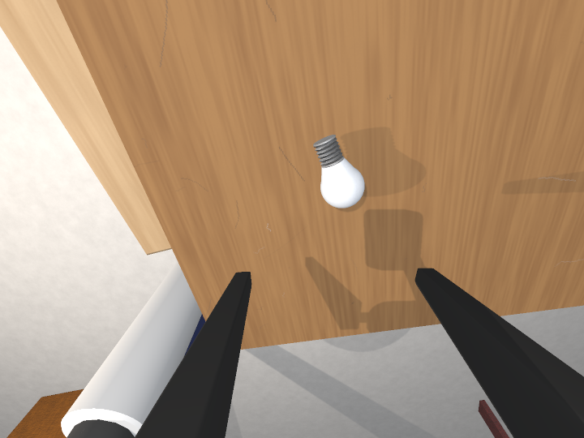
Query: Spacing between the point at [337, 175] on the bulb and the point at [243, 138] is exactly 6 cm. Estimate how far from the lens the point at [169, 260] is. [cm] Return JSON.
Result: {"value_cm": 120}
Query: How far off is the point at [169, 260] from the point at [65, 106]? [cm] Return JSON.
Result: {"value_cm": 121}
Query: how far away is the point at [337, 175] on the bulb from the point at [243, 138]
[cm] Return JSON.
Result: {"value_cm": 6}
